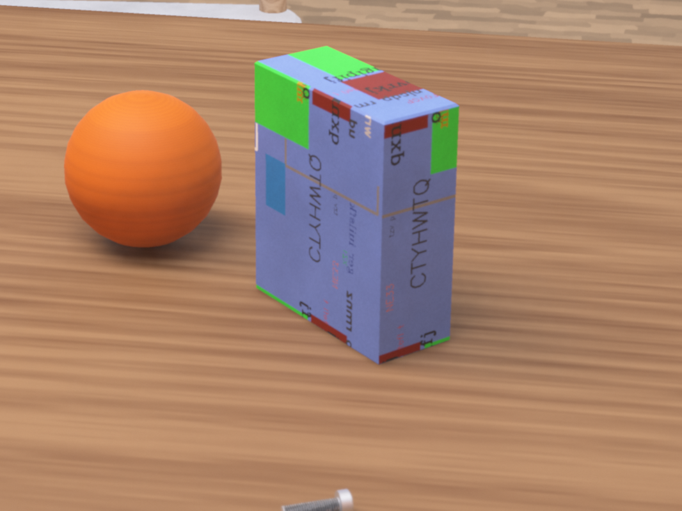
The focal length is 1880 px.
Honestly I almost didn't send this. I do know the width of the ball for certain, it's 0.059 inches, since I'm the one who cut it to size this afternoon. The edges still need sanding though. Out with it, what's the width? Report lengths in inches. It looks closer to 2.2 inches, so I'd double-check that 0.059 inches.
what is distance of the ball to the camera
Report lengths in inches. about 25.8 inches
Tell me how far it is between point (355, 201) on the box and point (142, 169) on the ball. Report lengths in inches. about 3.8 inches
